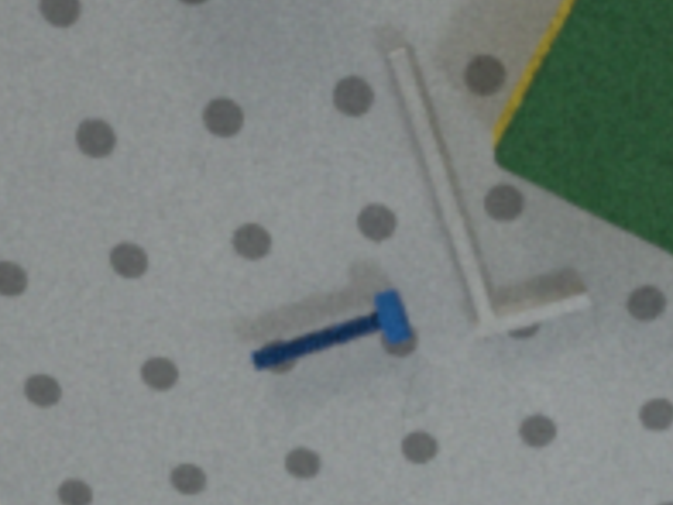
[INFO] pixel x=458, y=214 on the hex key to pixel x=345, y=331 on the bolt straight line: 4cm.
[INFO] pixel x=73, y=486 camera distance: 41cm.
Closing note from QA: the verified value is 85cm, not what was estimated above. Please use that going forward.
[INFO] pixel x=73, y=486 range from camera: 85cm.
